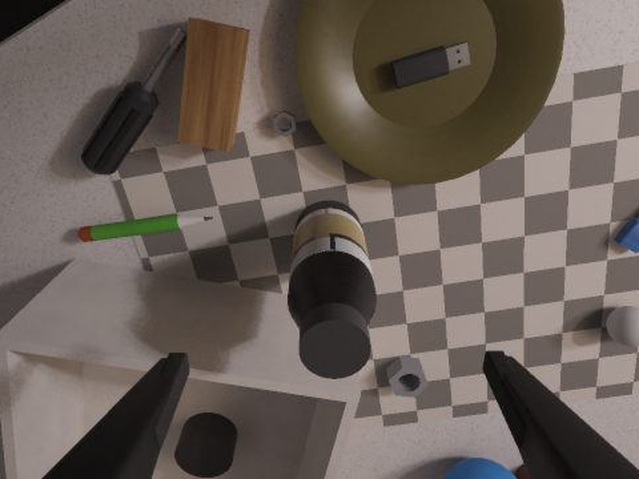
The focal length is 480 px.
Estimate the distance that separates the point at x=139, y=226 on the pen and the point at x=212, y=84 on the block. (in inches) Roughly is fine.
4 inches.
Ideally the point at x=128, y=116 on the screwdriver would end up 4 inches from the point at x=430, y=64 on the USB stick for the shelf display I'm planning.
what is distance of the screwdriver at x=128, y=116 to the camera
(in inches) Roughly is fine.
10 inches.
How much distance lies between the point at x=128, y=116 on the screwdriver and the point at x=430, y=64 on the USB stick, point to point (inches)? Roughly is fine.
7 inches.
